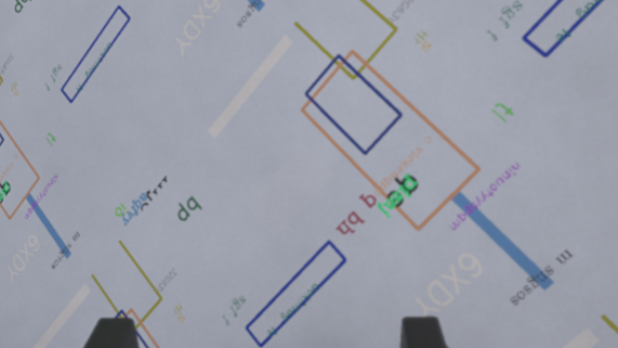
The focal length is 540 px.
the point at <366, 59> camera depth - 12 cm
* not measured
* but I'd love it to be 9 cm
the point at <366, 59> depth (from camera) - 12 cm
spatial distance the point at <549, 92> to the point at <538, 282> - 4 cm
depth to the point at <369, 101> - 12 cm
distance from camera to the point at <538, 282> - 10 cm
